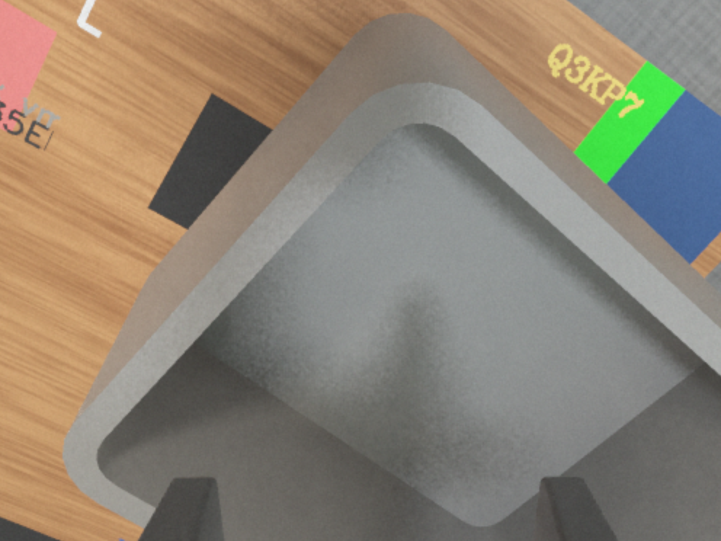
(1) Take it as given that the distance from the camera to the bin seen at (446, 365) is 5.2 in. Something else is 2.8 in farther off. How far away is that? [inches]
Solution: That would be 8 in.
